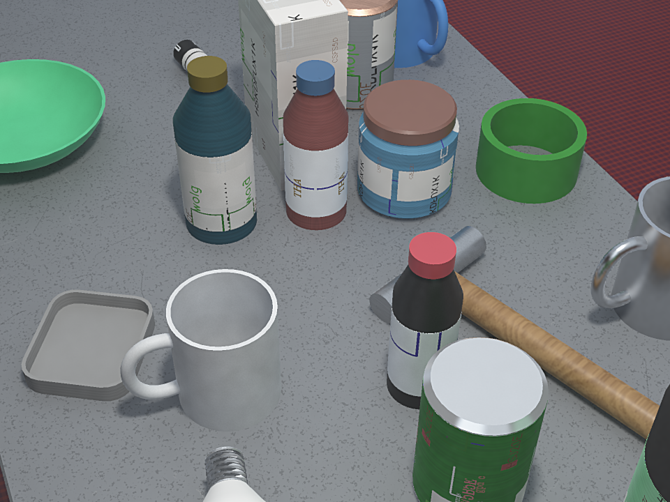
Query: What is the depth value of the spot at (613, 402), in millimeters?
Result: Maybe 688 mm.
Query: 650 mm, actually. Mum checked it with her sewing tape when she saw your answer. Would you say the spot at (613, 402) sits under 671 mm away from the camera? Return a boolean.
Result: true
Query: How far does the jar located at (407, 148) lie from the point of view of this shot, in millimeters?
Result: The camera is 756 mm from the jar located at (407, 148).
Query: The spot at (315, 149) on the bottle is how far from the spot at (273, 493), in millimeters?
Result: It comes to 259 mm.
